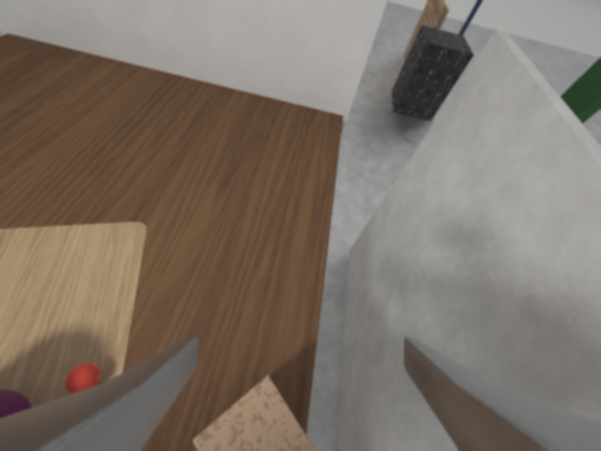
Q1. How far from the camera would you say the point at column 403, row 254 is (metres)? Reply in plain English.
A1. Depth: 0.593 m.

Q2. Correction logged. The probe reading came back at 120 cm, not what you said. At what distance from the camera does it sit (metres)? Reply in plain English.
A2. That's given as 1.2 m.

